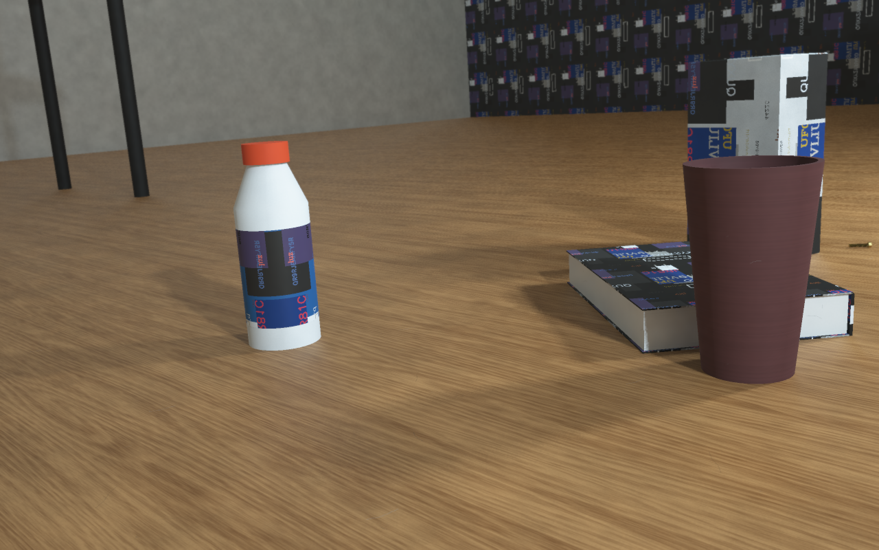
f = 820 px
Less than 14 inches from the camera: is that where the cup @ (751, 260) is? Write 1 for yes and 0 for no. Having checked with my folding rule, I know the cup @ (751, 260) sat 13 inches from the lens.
1
